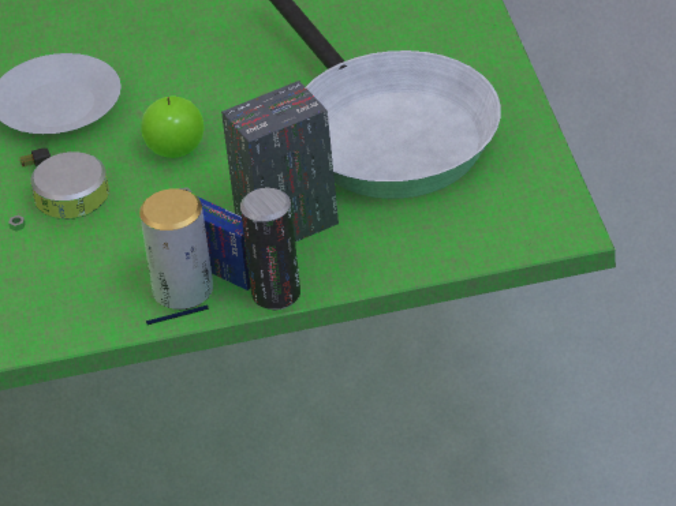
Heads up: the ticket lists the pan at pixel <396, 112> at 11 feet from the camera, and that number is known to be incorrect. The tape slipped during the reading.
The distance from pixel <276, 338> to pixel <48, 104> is 2 feet.
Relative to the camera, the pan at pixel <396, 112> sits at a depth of 10 feet.
